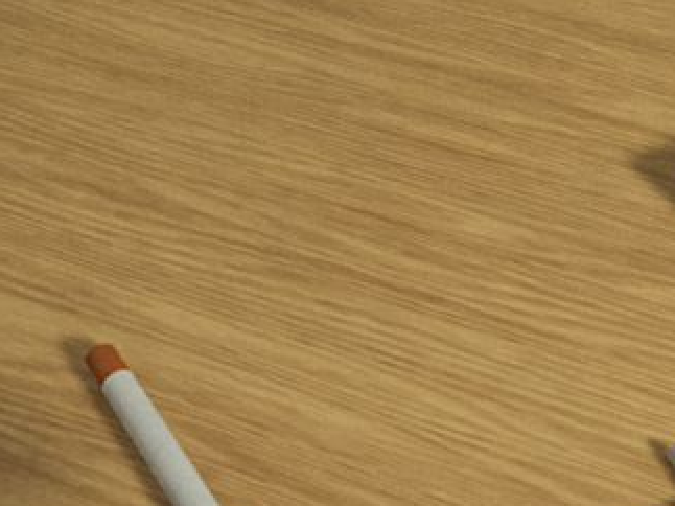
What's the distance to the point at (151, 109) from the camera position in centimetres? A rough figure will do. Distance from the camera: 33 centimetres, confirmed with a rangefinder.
33 centimetres
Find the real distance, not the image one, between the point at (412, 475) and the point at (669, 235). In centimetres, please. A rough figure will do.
about 15 centimetres
